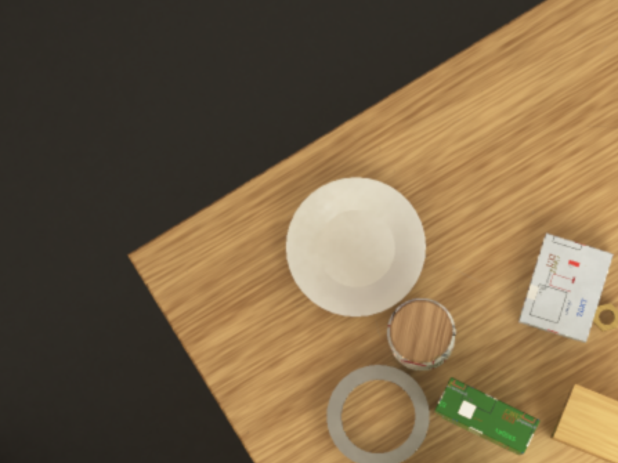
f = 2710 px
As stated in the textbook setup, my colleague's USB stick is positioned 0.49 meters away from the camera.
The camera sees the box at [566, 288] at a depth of 2.75 meters.
